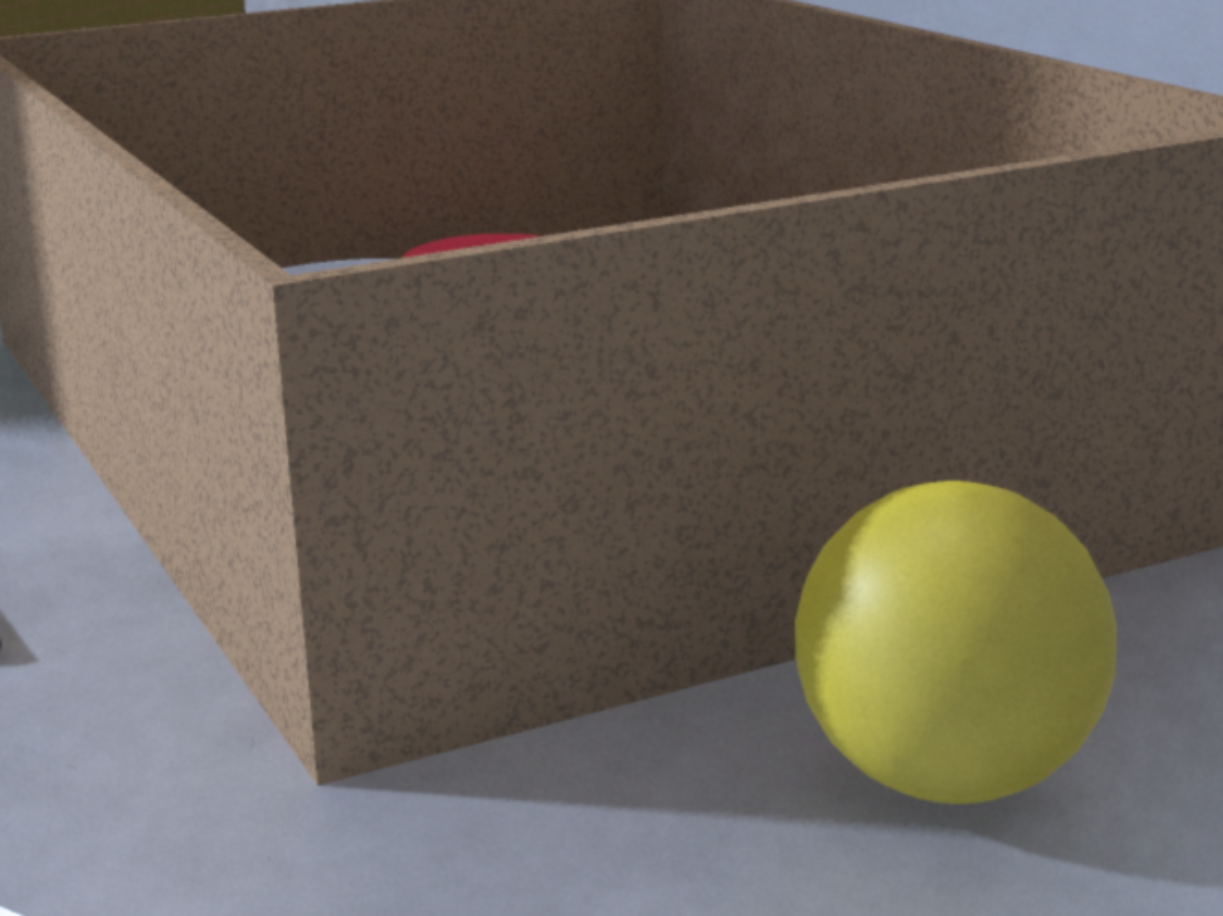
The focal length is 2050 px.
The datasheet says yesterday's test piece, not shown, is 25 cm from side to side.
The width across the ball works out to 7 cm.
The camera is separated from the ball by 42 cm.
